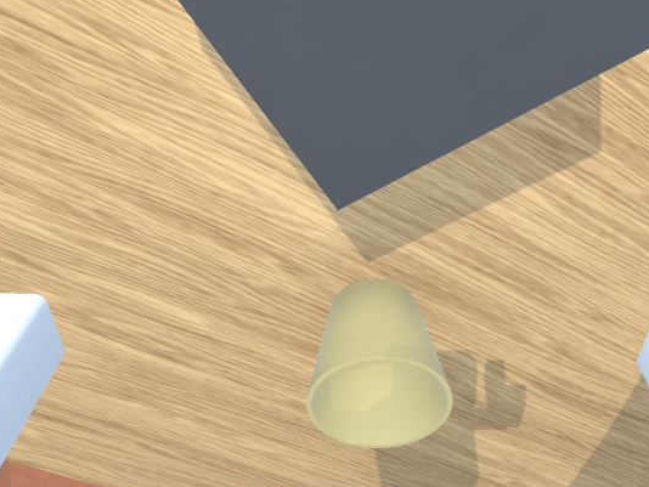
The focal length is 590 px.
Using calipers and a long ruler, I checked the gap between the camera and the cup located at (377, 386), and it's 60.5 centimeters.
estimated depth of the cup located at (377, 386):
60.5 centimeters
